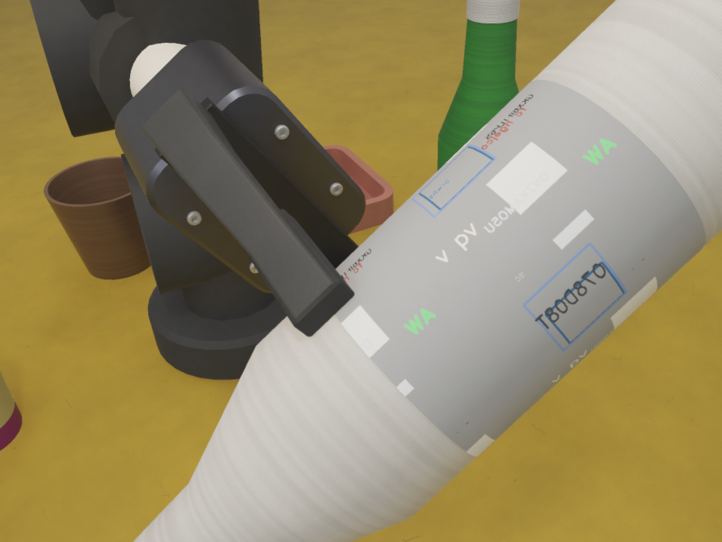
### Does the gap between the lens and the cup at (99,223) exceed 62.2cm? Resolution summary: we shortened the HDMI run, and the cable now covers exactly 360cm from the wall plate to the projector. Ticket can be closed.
No

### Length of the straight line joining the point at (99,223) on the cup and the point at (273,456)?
roughly 42.3cm

